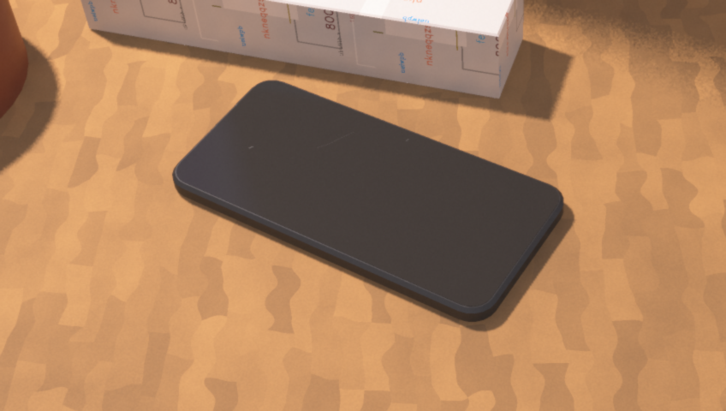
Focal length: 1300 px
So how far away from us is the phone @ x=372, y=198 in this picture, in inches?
20.3in
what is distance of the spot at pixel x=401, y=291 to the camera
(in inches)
19.2in
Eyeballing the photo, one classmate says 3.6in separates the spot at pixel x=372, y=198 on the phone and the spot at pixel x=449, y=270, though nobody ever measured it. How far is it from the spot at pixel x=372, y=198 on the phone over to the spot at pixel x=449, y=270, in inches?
1.9in
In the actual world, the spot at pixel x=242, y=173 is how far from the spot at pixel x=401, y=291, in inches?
3.5in
